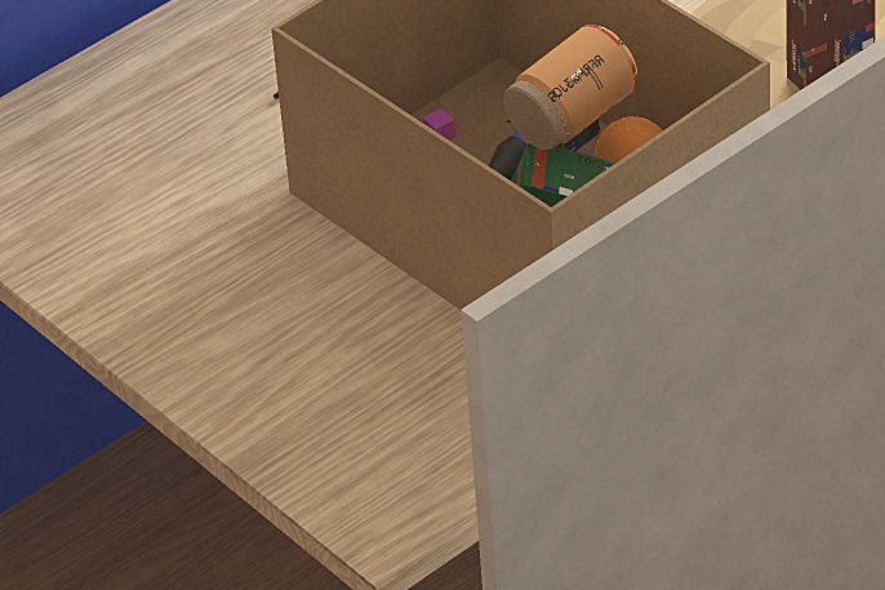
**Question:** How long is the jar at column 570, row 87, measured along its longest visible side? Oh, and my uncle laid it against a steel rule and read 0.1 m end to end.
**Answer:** 0.1 m.

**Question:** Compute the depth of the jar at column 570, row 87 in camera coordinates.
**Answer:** That's 2.99 m.

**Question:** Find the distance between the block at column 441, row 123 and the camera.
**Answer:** 3.19 m from the camera.

